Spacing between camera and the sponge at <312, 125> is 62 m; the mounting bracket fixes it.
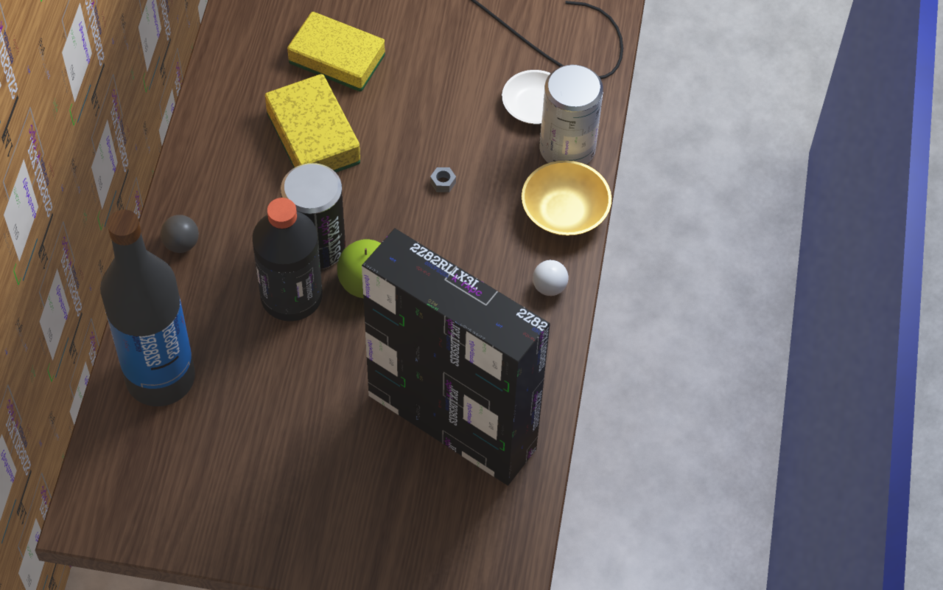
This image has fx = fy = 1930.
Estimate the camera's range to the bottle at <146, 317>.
1.93 m
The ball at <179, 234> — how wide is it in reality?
0.04 m
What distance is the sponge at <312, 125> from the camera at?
That 62 m doesn't fit this picture. I'd estimate 2.23 m.
